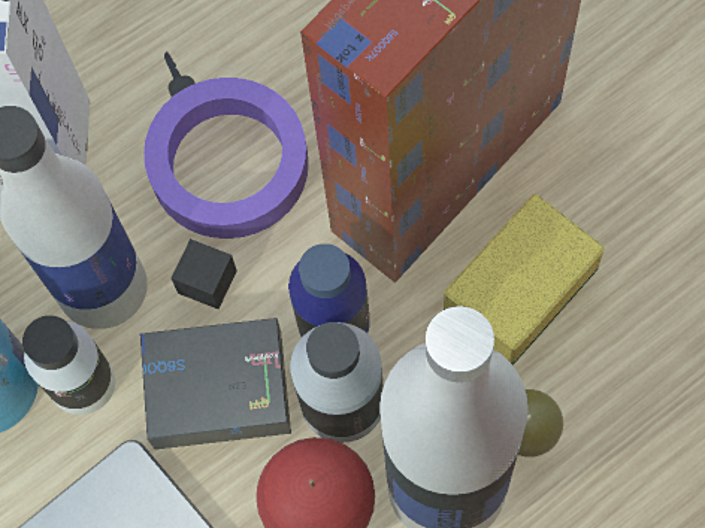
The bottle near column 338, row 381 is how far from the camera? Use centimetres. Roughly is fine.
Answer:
84 cm
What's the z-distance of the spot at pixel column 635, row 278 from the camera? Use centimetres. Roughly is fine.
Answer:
96 cm
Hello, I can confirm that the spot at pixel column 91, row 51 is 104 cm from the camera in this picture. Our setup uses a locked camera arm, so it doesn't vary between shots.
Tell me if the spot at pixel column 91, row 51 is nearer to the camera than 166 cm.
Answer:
yep
